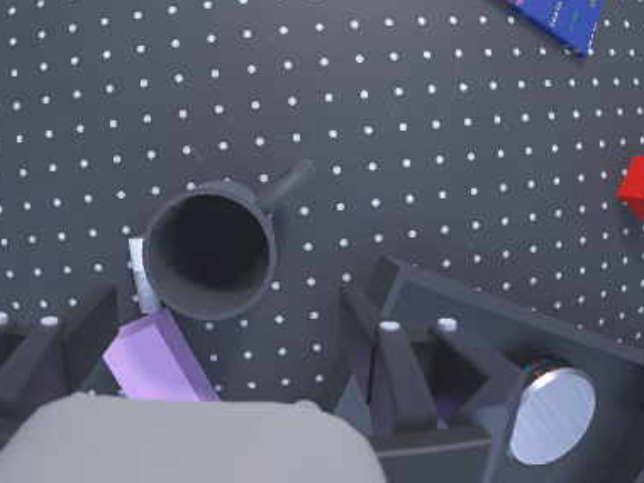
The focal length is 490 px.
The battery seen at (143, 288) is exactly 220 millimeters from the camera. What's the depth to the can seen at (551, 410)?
241 millimeters.

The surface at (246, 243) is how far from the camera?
It's 230 millimeters away.

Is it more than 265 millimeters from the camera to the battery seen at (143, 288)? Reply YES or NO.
NO

